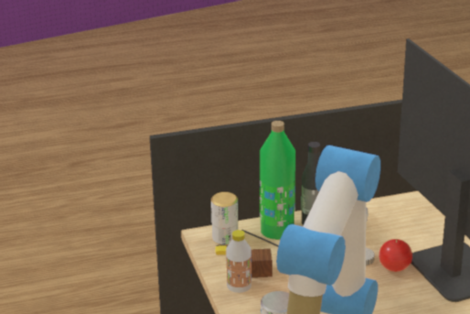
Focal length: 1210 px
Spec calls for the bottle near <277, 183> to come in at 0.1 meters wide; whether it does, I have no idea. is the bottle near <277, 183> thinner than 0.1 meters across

Yes.

